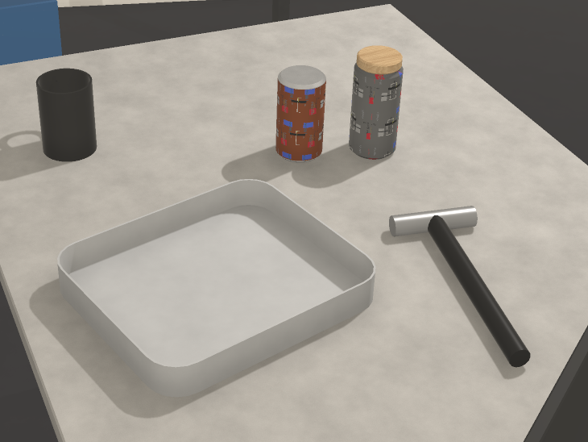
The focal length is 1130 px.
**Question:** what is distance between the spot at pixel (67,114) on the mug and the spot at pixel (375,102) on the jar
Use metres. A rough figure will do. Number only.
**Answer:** 0.4

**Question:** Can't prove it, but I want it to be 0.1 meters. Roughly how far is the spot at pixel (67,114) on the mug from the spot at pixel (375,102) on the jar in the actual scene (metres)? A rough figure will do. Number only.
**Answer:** 0.4

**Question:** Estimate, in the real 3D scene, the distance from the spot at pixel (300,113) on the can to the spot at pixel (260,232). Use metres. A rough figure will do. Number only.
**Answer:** 0.2

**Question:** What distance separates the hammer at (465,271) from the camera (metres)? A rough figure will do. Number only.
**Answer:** 1.3

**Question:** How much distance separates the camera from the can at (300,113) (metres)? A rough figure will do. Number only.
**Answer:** 1.5

